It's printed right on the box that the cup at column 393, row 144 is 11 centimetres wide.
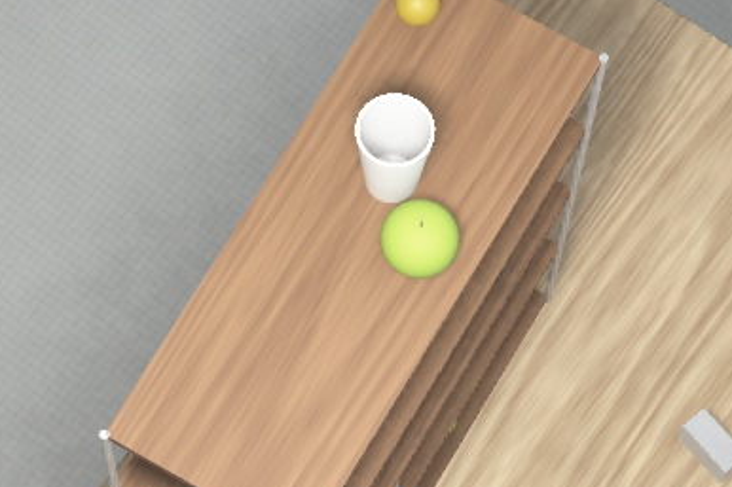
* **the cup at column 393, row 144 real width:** 11 centimetres
